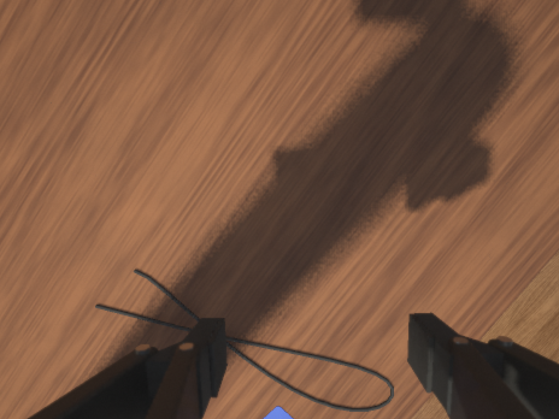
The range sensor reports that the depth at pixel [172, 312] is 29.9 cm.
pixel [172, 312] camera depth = 29.9 cm
